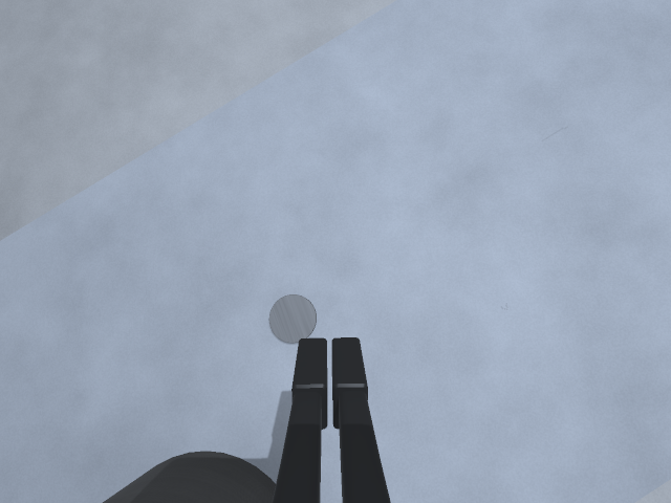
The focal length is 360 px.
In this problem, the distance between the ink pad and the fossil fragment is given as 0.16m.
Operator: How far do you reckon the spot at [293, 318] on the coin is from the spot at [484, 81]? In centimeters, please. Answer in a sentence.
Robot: It comes to 14.4cm.
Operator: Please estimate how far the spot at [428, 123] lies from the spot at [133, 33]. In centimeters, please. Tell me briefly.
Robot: Roughly 16.7cm in a straight line.
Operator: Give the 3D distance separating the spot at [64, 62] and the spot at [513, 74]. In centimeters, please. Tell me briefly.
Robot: 23.6cm
